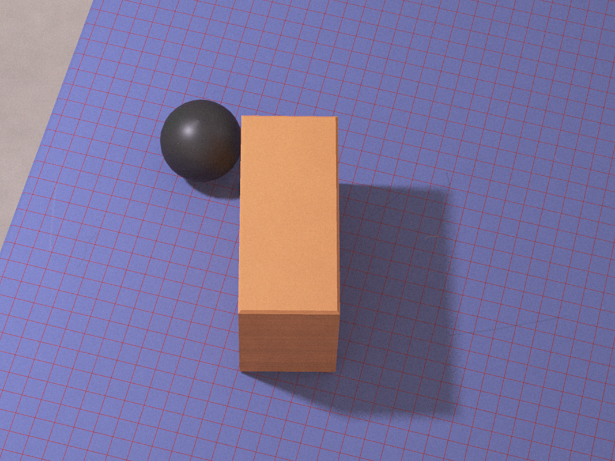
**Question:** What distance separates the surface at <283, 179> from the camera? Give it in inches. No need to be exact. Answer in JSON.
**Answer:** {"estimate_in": 40}

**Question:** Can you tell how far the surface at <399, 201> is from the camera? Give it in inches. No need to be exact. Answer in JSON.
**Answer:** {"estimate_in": 43}

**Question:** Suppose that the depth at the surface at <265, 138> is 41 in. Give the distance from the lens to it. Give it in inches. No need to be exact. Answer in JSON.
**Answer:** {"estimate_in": 41}

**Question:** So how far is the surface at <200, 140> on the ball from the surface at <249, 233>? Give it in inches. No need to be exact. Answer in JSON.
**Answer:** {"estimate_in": 3}

